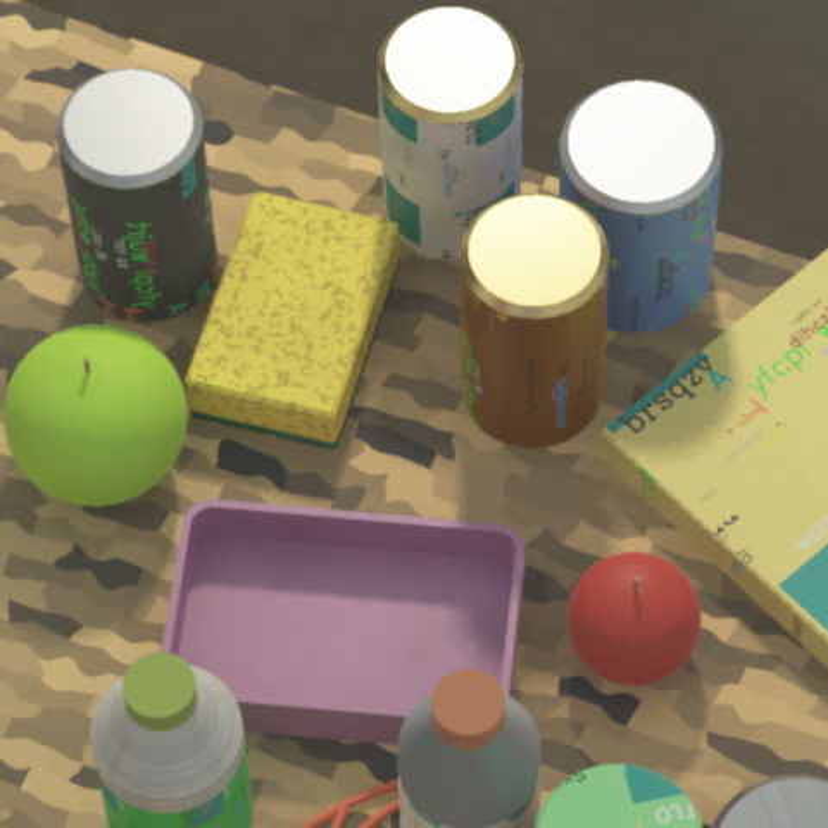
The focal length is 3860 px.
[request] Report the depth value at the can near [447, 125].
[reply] About 175 cm.
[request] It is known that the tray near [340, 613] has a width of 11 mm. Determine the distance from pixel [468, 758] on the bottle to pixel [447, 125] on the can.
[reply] About 32 cm.
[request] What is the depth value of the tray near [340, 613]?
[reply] About 175 cm.
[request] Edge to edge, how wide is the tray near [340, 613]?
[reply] That 11 mm doesn't fit this picture. I'd estimate 11 cm.
